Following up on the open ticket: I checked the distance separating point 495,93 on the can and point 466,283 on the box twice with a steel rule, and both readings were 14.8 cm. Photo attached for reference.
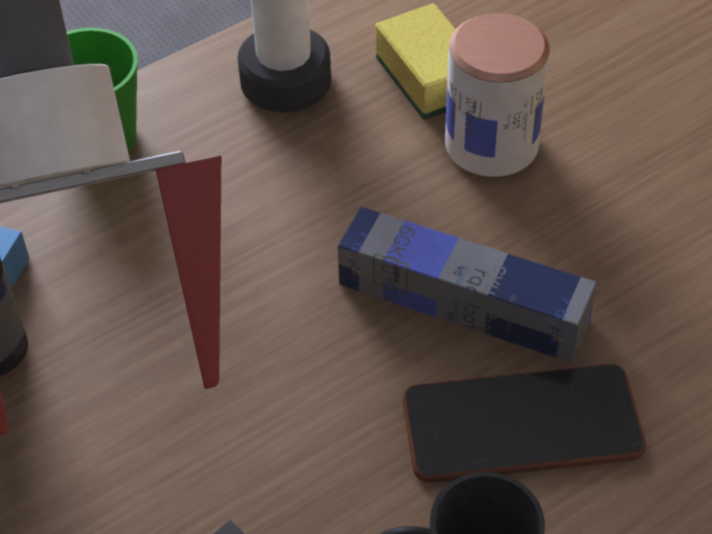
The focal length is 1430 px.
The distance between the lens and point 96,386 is 99.9 cm.
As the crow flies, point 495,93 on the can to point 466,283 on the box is 14.8 cm.
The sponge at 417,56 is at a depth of 114.6 cm.
